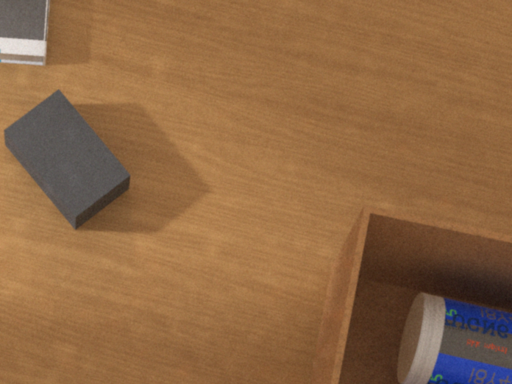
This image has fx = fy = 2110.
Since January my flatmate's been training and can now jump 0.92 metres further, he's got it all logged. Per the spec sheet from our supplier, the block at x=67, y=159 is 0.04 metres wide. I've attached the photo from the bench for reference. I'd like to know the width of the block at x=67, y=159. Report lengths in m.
0.04 metres
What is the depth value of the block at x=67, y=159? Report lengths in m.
Approx. 1.1 metres
